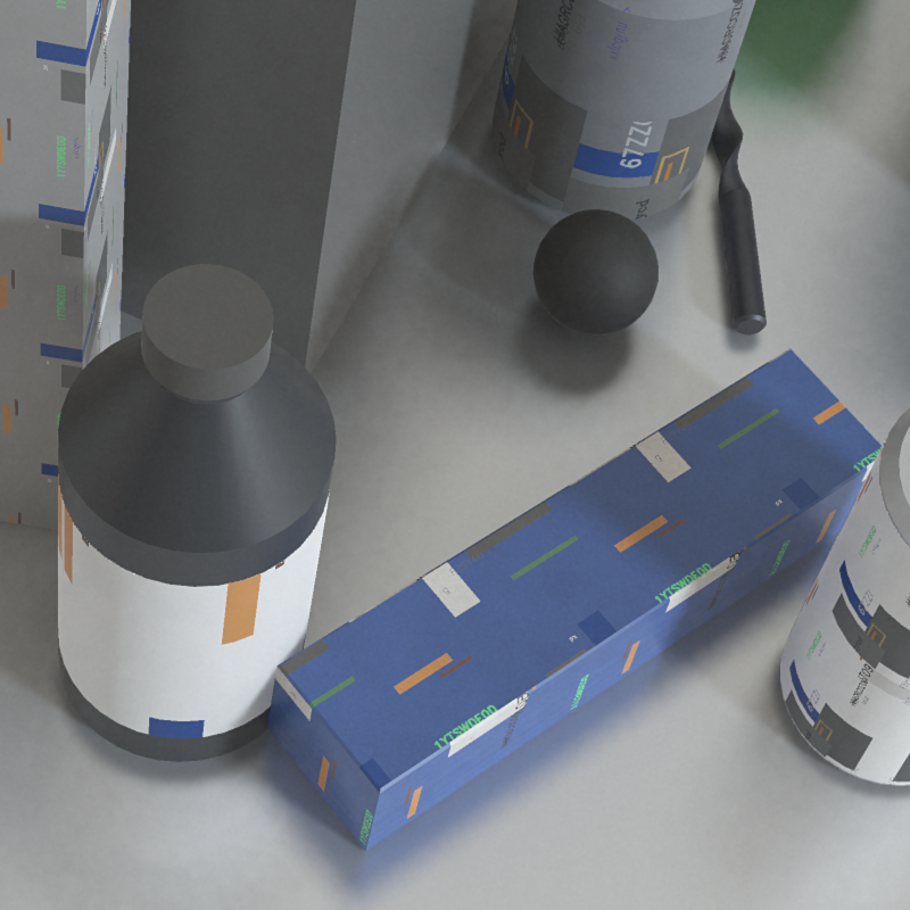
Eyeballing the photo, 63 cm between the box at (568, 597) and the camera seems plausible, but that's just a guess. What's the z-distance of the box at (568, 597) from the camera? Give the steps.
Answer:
Physical span ≈ 5.8 cm
Edge pixels: (524, 512), (632, 672)
Span in the image = sqrt((632 - 524)^2 + (672 - 512)^2) = 193 px
Focal length ≈ 2560 px
Depth = focal length * physical span / span in the image = 2560 * 5.8 / 193 = 76.9 cm
